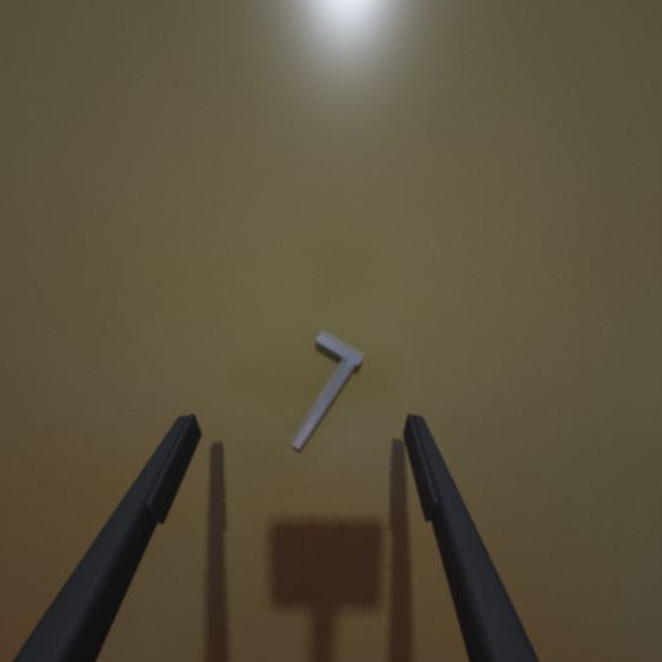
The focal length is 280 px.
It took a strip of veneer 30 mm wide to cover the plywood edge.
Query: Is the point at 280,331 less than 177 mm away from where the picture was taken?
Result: yes
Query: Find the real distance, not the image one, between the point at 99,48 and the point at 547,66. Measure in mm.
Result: 186 mm
